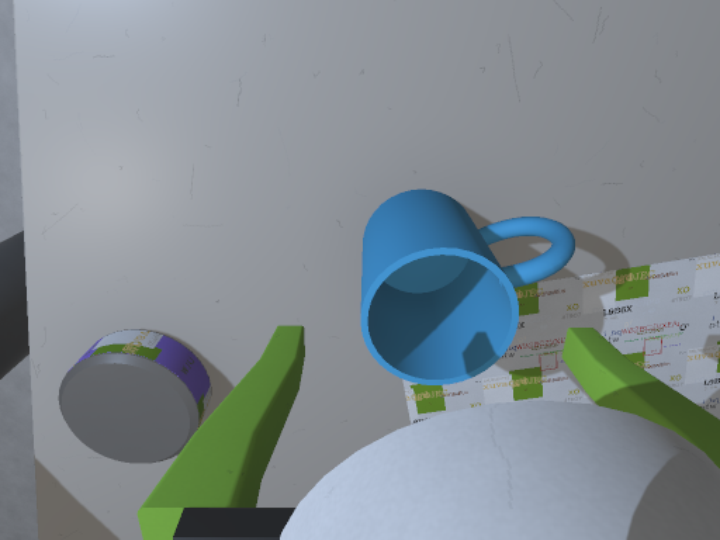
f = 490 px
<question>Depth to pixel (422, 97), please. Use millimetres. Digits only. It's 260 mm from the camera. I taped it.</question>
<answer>260</answer>
